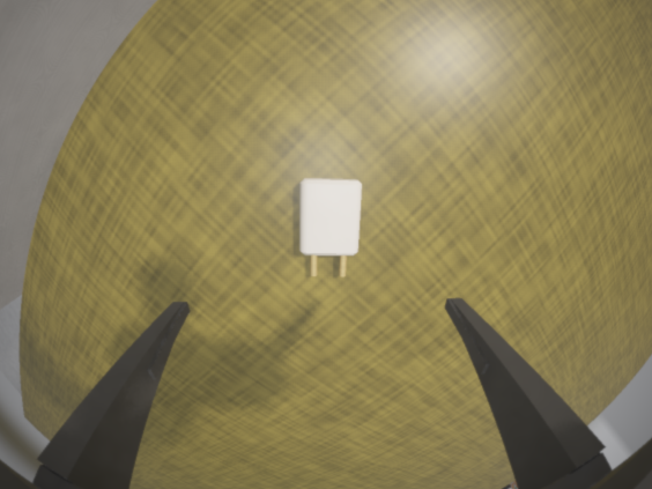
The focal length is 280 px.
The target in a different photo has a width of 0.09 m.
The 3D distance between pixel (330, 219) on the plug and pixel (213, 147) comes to 0.088 m.
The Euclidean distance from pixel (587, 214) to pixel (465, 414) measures 0.25 m.
